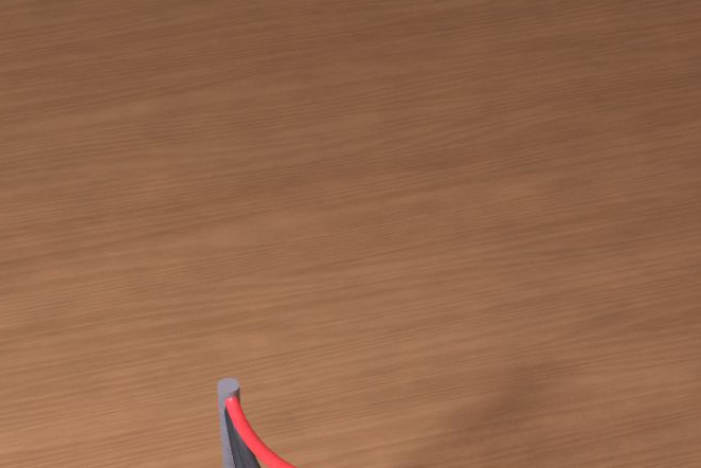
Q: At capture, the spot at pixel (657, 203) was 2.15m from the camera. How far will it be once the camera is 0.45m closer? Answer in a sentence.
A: That comes to 1.7m.
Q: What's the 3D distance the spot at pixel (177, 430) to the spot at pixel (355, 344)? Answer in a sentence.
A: I get 0.22m.
